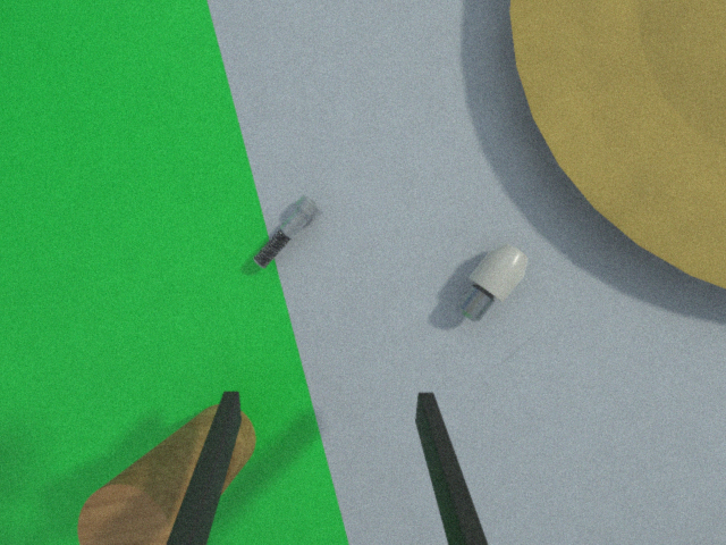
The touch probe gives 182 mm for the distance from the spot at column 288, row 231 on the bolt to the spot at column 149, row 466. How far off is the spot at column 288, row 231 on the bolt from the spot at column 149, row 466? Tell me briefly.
Straight line: 182 mm.
